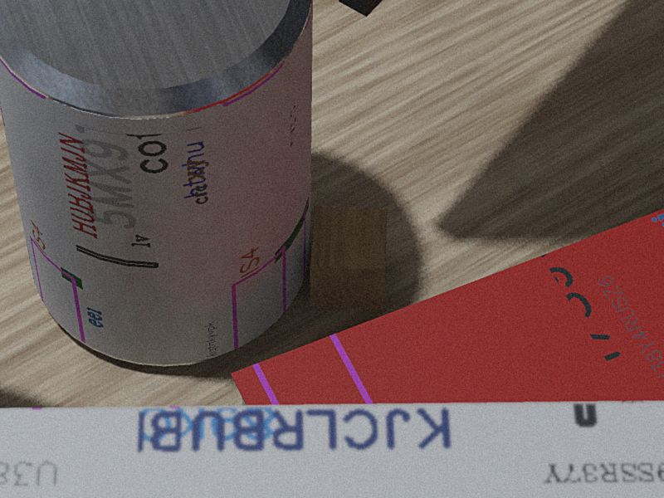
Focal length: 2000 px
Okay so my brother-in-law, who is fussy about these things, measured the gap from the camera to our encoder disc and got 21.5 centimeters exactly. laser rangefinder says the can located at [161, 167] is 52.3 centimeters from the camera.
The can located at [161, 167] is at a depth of 52.3 centimeters.
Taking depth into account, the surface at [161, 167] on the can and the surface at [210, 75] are 3.1 centimeters apart.
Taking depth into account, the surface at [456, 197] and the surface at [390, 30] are 7.4 centimeters apart.
